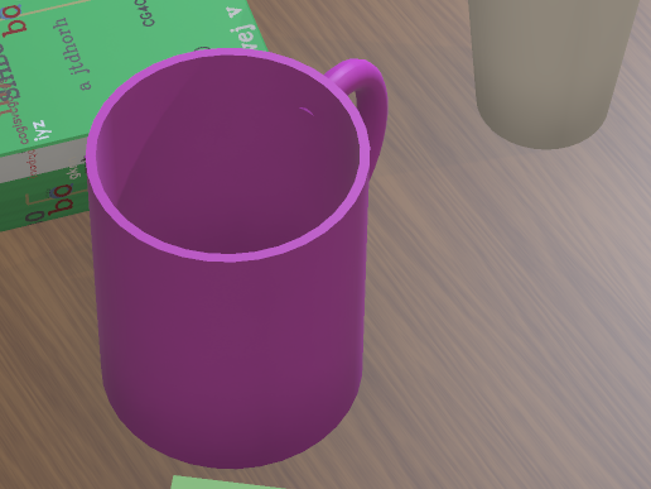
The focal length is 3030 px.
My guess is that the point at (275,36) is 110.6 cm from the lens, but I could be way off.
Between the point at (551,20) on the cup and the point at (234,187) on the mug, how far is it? 11.5 cm
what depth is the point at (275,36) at 106.2 cm
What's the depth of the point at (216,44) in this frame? 100.7 cm
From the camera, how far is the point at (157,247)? 86.9 cm
